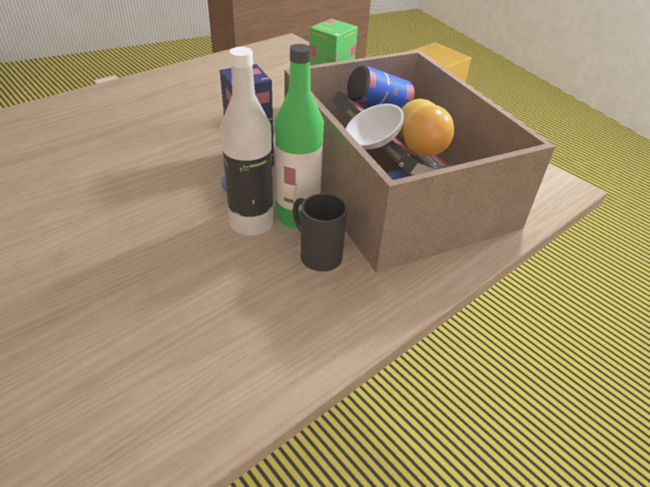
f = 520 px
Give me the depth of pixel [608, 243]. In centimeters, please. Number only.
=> 233
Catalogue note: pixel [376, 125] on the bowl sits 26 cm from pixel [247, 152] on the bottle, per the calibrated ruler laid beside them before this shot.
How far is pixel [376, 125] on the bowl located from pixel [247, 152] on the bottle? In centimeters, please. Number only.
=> 26
